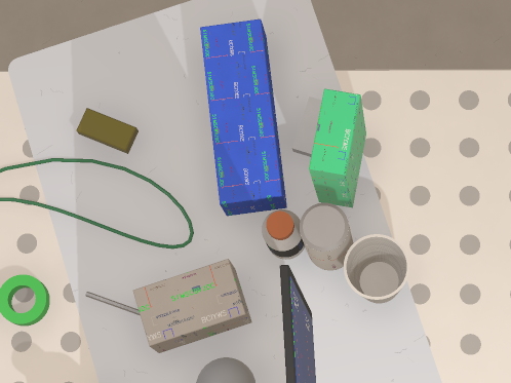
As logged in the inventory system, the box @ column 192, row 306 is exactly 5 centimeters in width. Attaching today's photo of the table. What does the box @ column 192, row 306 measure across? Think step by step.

Real size = 5.0 cm (from the question)
There's nothing to calculate: the width is 5.0 cm.
